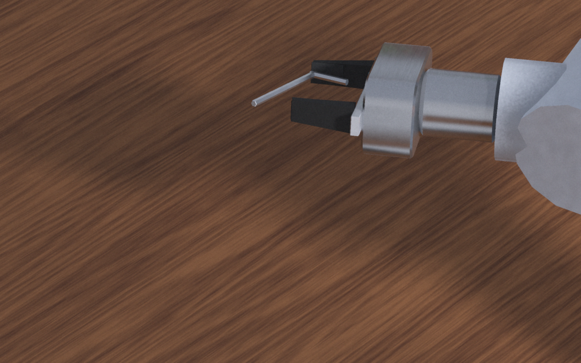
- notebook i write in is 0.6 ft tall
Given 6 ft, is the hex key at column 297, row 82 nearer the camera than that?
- yep
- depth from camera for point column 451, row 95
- Somewhere near 4.5 ft.
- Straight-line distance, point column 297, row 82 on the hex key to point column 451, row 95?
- They're about 0.4 ft apart.
